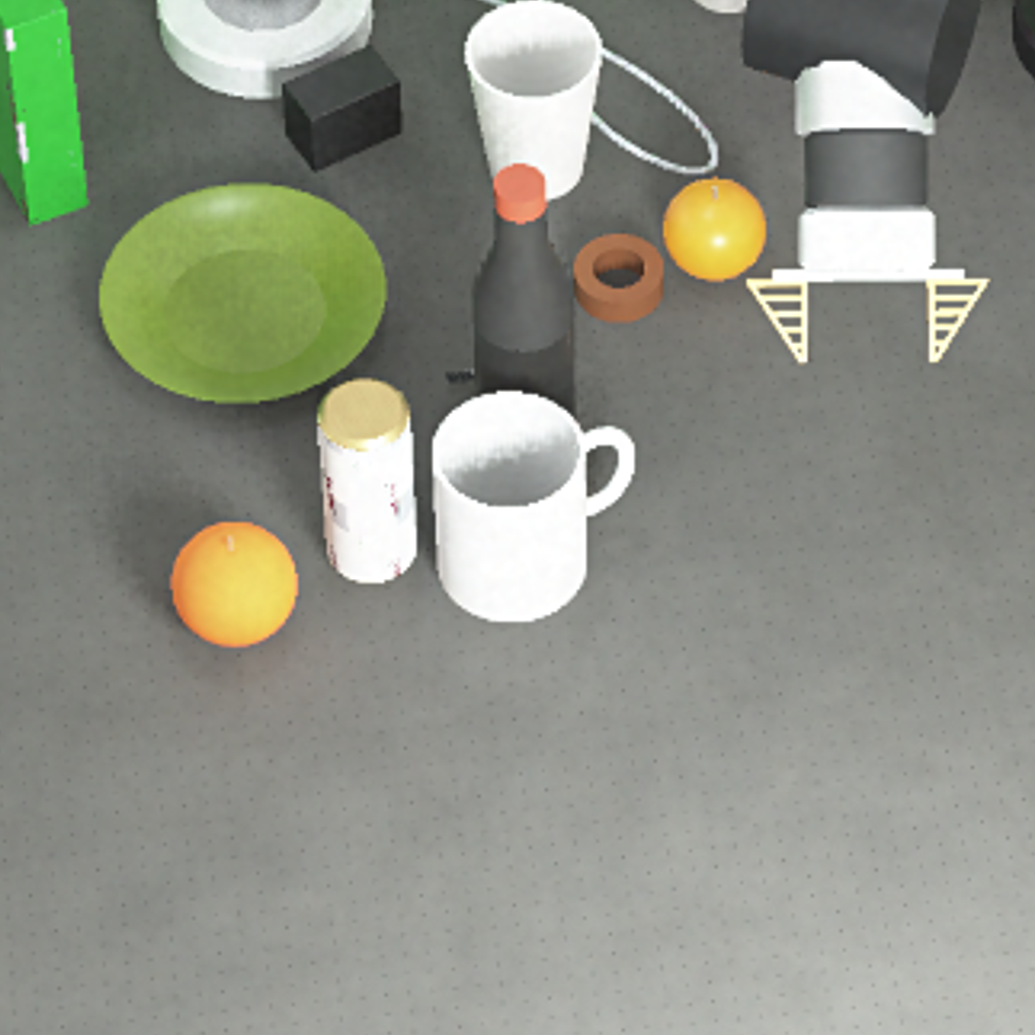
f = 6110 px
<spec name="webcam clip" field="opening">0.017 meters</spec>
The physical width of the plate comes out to 0.17 meters.
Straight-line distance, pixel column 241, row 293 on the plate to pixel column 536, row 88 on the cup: 0.23 meters.
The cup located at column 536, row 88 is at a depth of 3.81 meters.
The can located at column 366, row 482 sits 3.53 meters from the camera.
